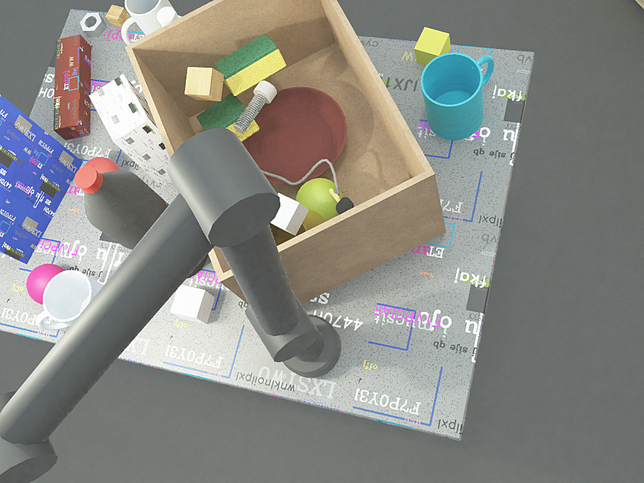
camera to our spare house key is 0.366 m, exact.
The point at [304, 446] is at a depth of 1.815 m.
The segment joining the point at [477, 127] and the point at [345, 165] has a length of 0.213 m.
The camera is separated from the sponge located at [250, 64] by 1.123 m.
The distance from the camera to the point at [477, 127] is 1.167 m.
